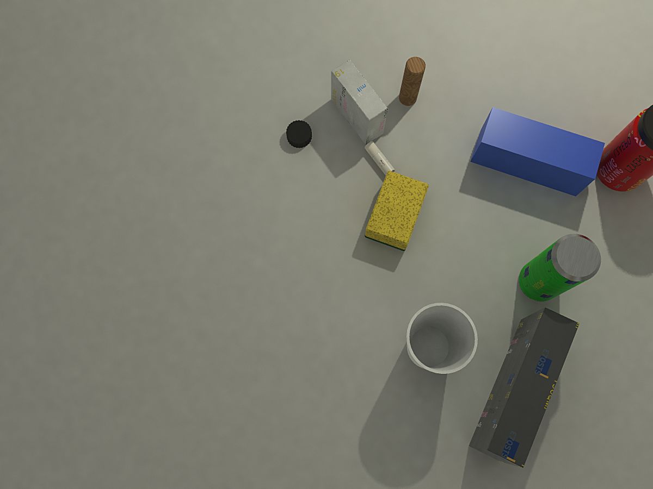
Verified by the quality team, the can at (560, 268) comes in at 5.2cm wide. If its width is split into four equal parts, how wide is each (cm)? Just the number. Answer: 1.3
